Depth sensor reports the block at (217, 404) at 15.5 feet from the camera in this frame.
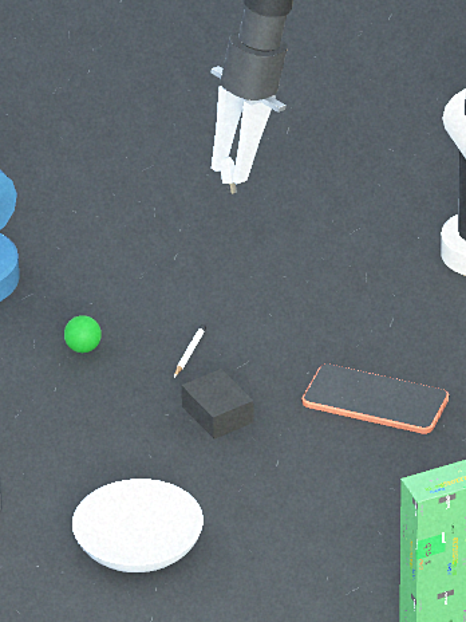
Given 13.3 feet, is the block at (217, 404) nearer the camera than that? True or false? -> False.
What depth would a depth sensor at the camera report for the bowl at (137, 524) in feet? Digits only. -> 15.1
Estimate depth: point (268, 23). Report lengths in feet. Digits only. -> 15.3
